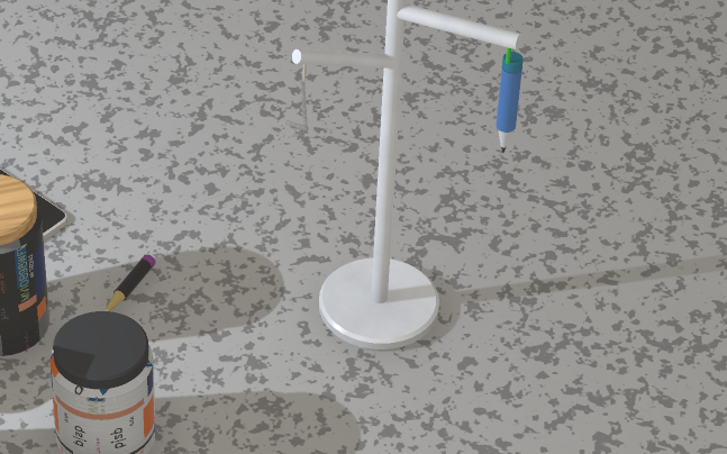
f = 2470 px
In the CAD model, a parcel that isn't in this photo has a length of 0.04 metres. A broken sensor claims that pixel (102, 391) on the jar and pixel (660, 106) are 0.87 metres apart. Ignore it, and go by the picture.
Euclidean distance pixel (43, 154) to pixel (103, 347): 0.4 metres
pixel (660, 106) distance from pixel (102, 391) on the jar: 0.73 metres
